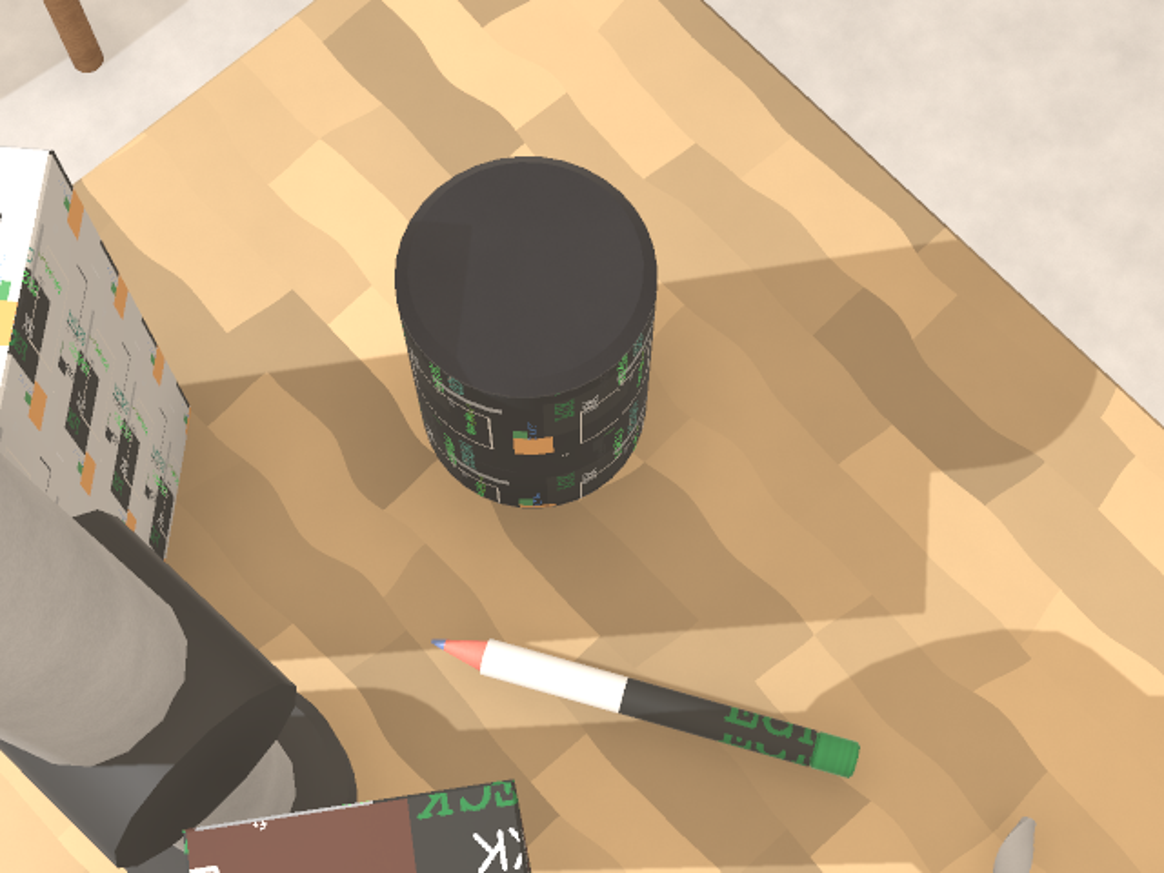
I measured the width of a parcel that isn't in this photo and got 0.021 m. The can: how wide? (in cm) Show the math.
Distance ≈ 55.1 cm
Edges: (402, 324), (651, 339)
Size in pixels = sqrt((651 - 402)^2 + (339 - 324)^2) = 249 px
Focal length ≈ 1970 px
Real size = distance * size in pixels / focal length = 55.1 * 249 / 1970 = 7.0 cm
